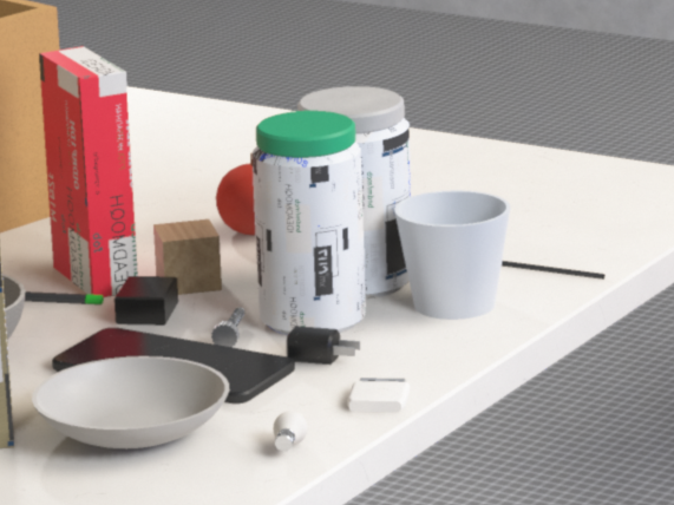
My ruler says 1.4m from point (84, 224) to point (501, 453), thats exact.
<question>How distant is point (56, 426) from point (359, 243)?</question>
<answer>0.27m</answer>
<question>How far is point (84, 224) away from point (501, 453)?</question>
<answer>1.4m</answer>
